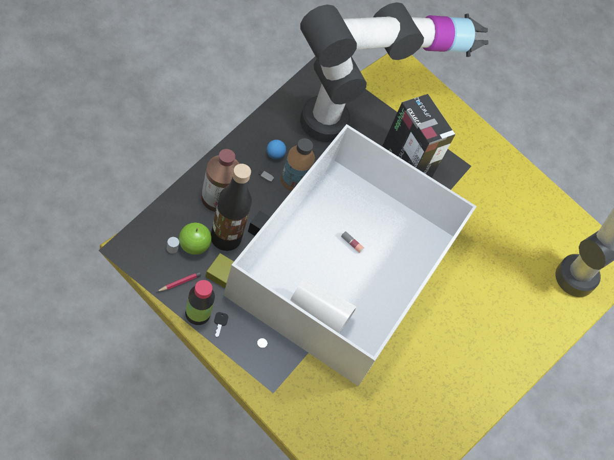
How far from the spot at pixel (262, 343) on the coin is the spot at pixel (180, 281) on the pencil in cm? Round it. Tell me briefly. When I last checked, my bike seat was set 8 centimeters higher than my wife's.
Looks like 19 centimeters.
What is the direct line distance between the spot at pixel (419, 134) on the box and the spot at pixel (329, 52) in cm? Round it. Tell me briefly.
About 26 centimeters, straight-line.
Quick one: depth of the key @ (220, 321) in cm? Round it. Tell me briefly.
Approximately 180 centimeters.
